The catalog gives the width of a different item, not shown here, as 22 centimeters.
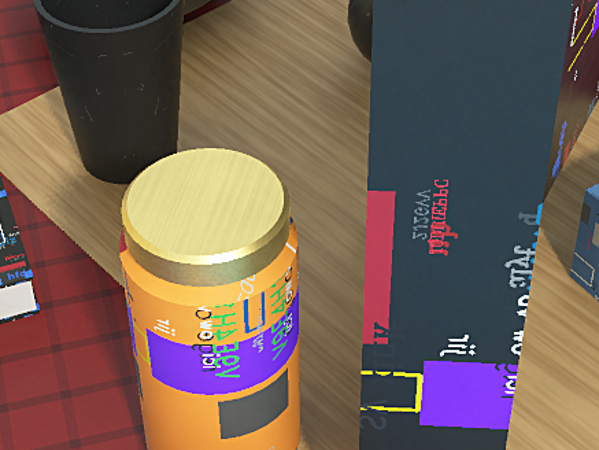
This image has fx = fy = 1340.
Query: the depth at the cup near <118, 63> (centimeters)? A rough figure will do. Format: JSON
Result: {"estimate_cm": 61}
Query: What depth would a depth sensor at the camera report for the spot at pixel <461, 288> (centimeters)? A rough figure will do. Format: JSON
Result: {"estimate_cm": 42}
